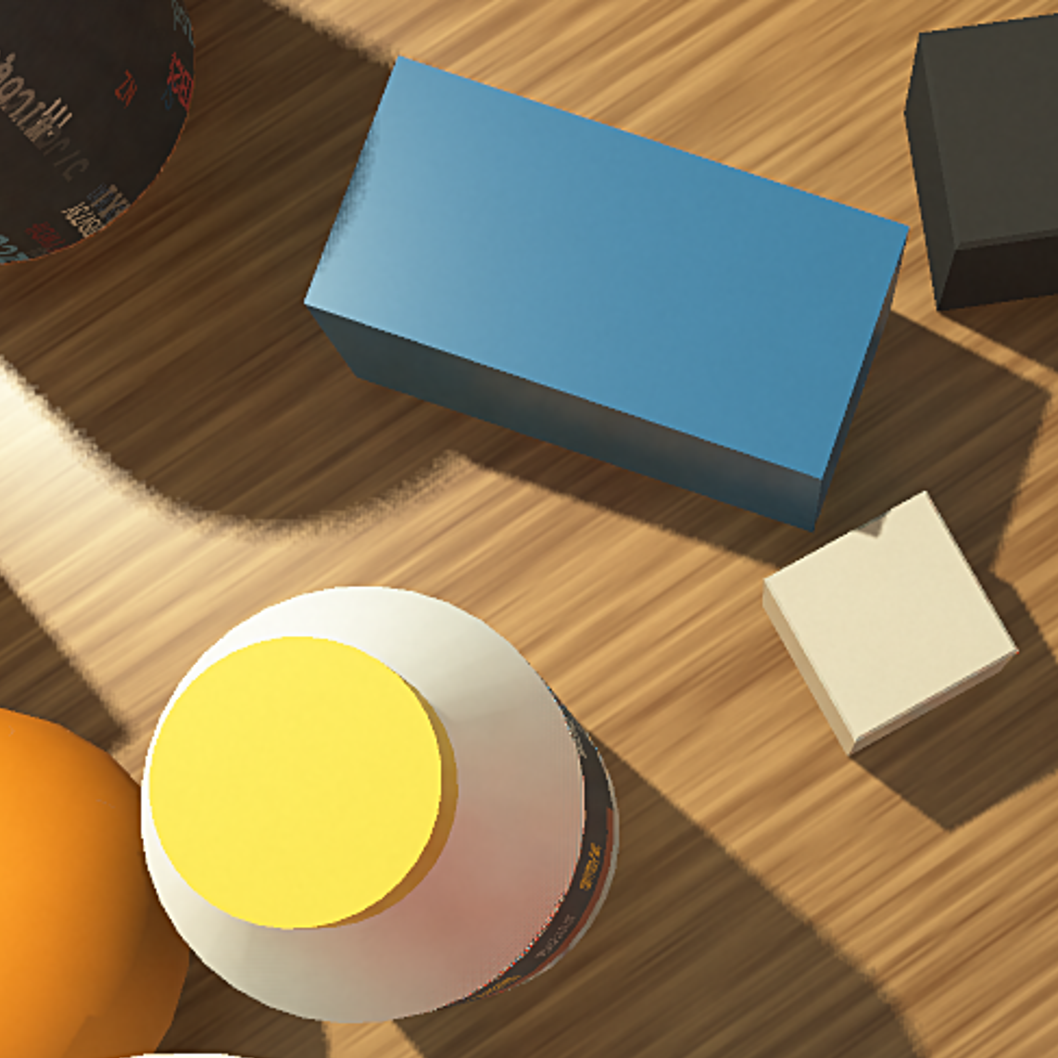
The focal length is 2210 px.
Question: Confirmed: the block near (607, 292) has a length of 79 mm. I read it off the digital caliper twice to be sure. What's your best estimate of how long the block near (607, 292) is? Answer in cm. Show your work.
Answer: Actual span: about 7.9 cm (from the question)
No estimate is needed, so the answer is 7.9 cm.
